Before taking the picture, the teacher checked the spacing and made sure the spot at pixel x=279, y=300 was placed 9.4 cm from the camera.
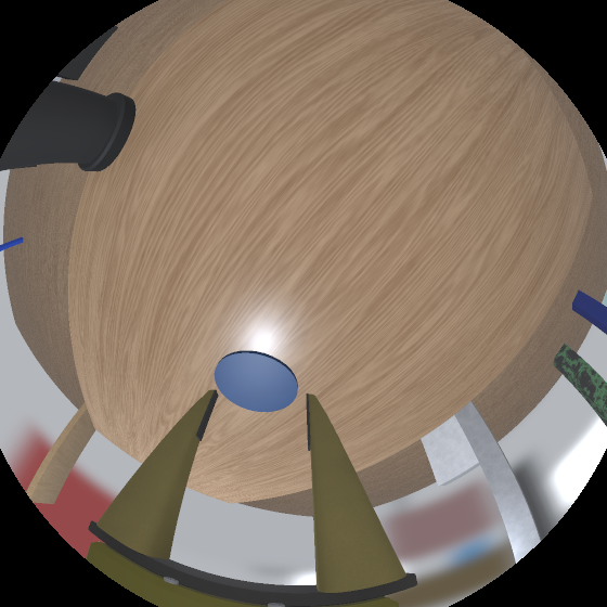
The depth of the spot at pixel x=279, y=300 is 9.4 cm.
